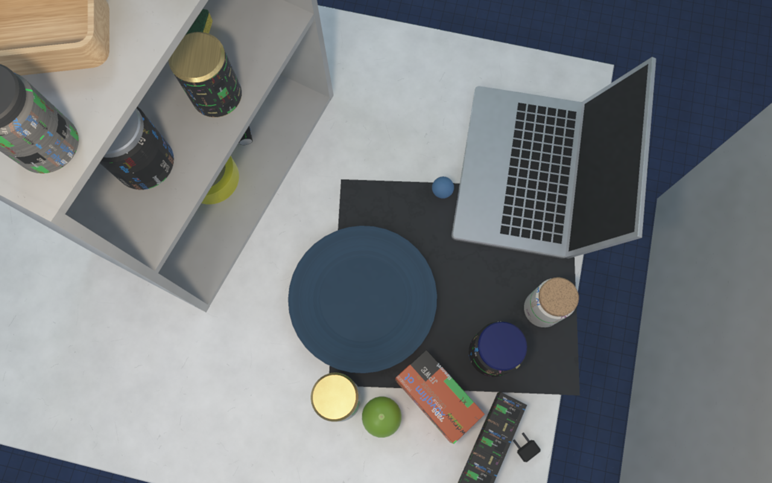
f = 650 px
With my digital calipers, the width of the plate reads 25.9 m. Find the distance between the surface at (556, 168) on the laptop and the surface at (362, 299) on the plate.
43.2 centimeters
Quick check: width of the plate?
About 25.9 centimeters, going by the photo. Is 25.9 m a typo?
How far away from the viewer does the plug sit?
107.6 centimeters
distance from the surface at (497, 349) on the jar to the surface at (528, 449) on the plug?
19.2 centimeters
